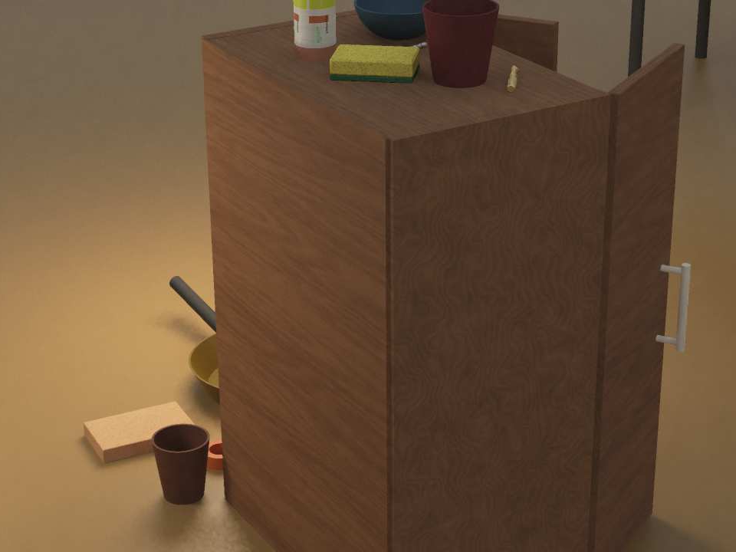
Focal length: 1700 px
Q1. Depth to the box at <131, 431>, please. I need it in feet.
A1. Approximately 7.9 feet

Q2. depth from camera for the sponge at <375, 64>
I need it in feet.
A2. Approximately 6 feet

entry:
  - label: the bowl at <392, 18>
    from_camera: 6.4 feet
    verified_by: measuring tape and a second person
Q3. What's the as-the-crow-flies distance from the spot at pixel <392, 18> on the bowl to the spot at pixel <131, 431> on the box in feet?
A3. Approximately 2.5 feet

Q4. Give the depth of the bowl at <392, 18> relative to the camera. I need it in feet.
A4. 6.4 feet

